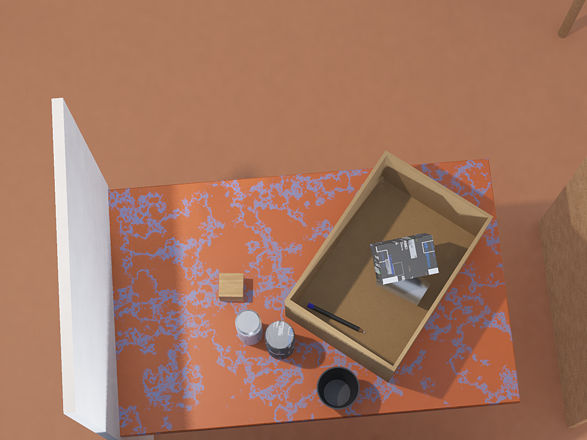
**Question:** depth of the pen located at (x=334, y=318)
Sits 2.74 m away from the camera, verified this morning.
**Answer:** 2.74 m

